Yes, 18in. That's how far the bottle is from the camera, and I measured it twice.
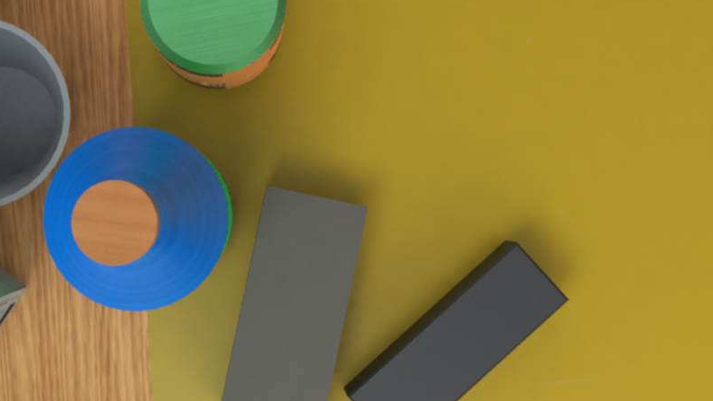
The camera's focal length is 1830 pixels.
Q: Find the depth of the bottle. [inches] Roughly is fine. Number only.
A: 18
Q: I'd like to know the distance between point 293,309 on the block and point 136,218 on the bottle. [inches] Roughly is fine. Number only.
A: 8
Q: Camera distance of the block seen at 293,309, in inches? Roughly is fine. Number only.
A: 25
